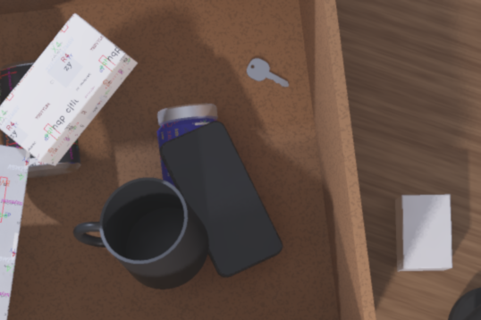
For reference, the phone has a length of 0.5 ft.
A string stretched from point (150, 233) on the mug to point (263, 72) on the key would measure 0.8 ft.
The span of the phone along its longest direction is 0.5 ft.
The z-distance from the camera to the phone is 6.1 ft.
